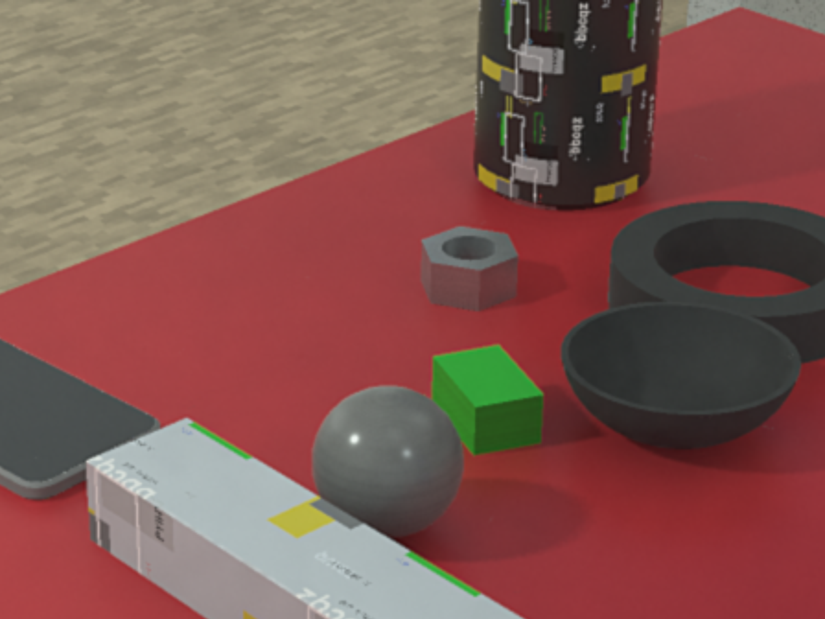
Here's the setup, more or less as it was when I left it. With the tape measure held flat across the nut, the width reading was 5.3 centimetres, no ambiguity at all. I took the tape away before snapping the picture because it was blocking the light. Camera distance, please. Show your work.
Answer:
True span ≈ 5.3 cm (given)
Opposite edges: (422, 268), (516, 268)
Span in pixels = 516 - 422 = 94 px
Focal length ≈ 2540 px
Distance = focal length · true span / span in pixels = 2540 · 5.3 / 94 = 143.2 cm
